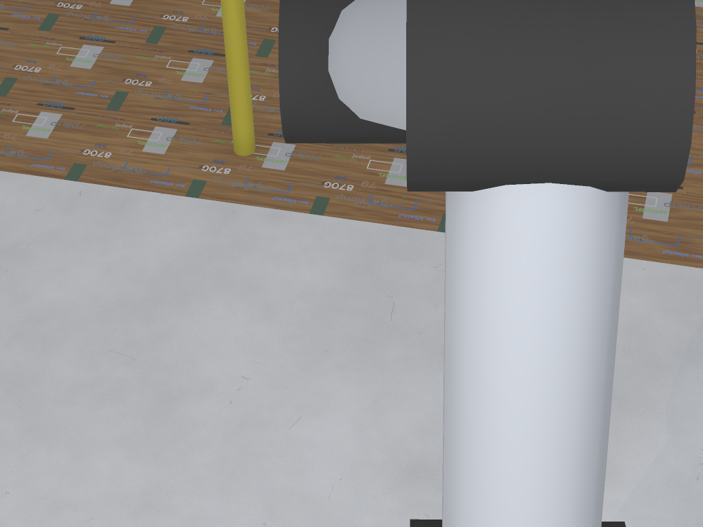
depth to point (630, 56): 46.4 cm
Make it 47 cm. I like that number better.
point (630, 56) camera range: 46.4 cm
